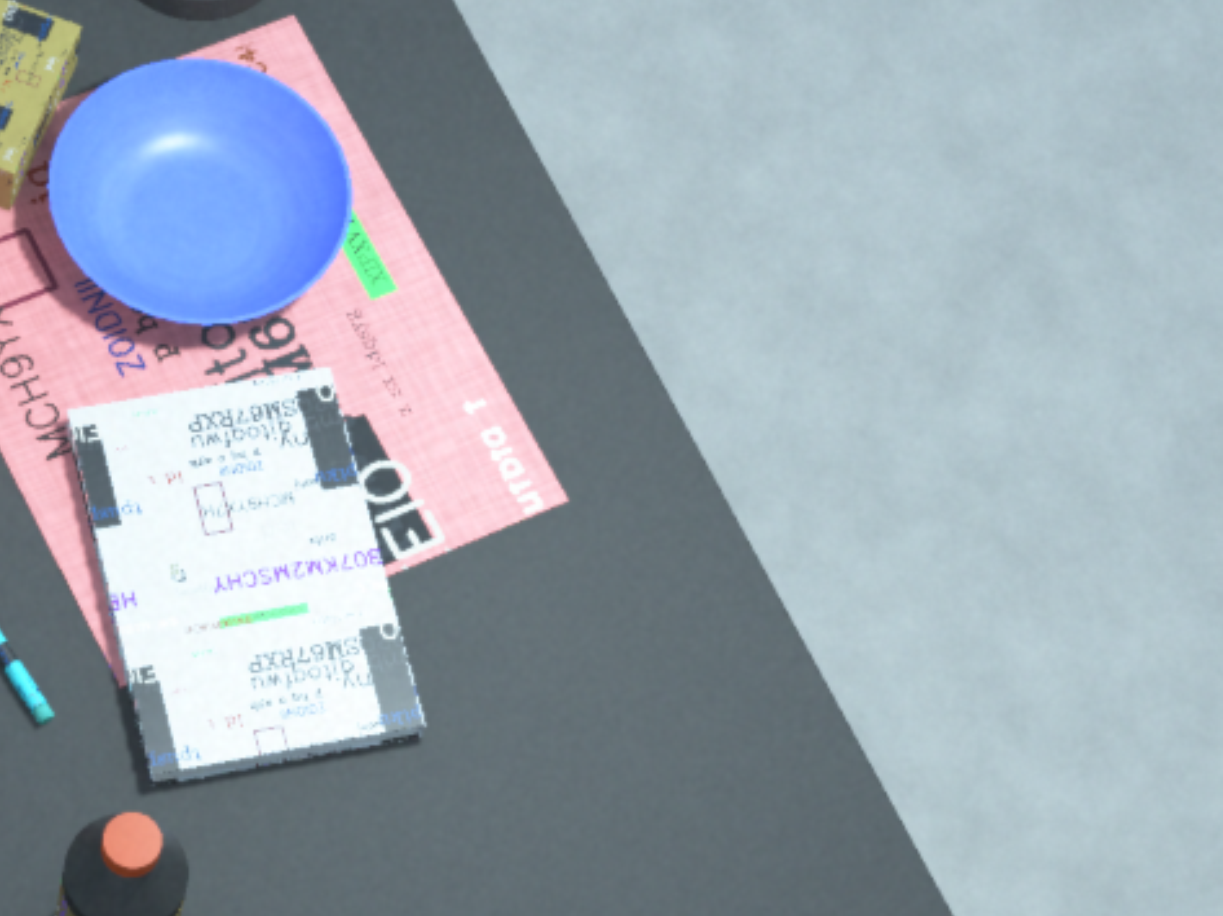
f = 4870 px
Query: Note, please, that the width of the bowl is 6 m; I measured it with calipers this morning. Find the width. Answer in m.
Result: I think there's been a mix-up: it looks like 0.17 m, not 6 m.
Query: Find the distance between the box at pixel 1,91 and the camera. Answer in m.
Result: 2.81 m
